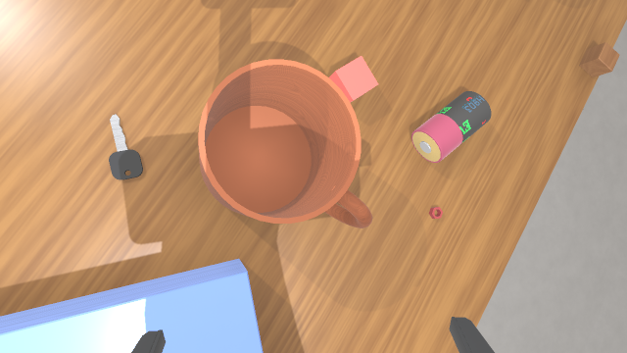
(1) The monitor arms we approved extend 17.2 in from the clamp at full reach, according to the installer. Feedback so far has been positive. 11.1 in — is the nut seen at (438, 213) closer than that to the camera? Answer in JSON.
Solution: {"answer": false}
